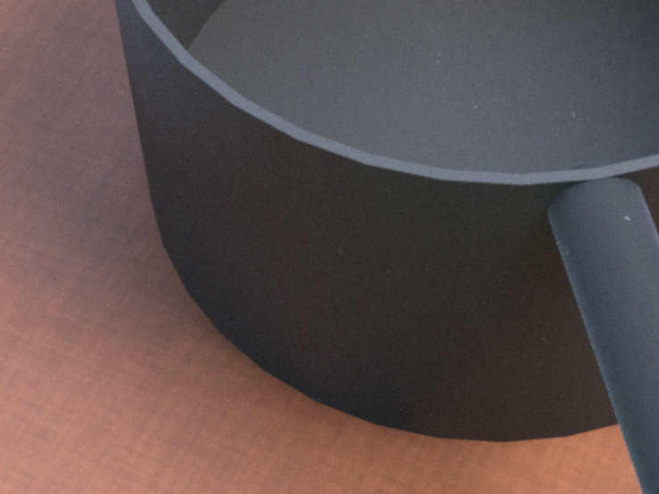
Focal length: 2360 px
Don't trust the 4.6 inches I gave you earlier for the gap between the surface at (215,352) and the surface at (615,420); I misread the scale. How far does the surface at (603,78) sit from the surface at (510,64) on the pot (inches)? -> 1.1 inches
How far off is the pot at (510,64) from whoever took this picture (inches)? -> 27 inches
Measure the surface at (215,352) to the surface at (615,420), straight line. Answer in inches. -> 4.3 inches
